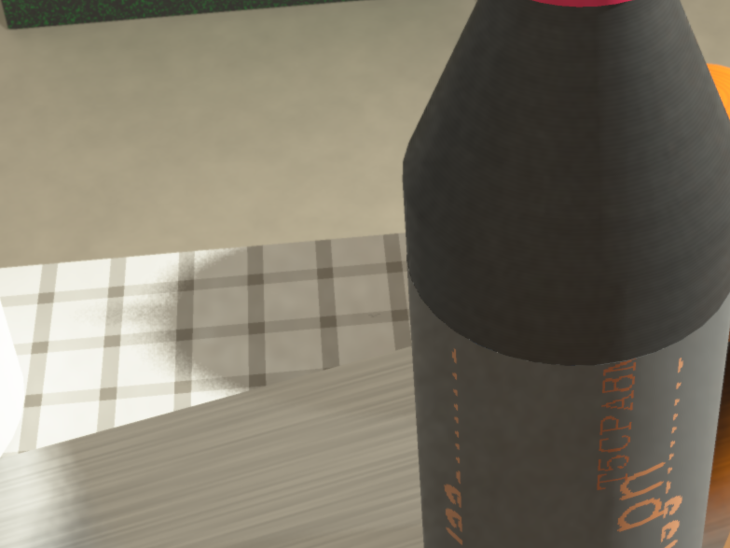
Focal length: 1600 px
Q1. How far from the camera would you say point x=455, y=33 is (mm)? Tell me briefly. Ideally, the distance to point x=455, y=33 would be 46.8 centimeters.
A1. I'd say 2017 millimeters.

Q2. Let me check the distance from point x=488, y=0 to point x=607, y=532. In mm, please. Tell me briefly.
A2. Estimated: 97 millimeters.

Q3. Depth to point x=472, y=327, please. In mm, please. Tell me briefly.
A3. About 249 millimeters.

